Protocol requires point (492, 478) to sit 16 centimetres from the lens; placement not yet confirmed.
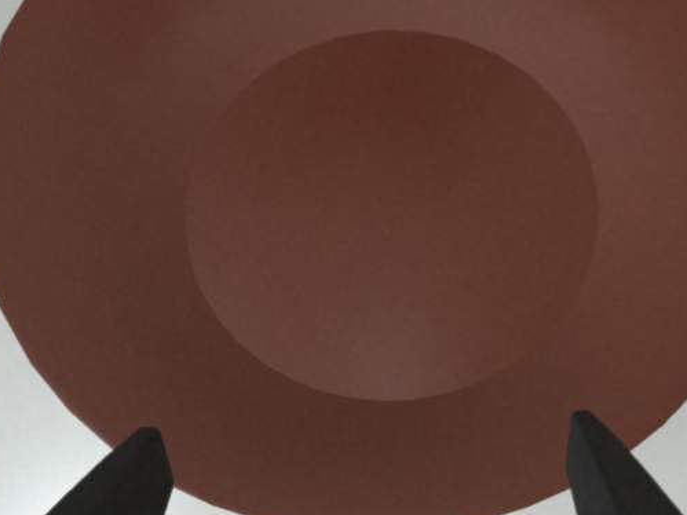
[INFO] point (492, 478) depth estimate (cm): 22.7
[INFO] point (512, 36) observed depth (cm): 16.4
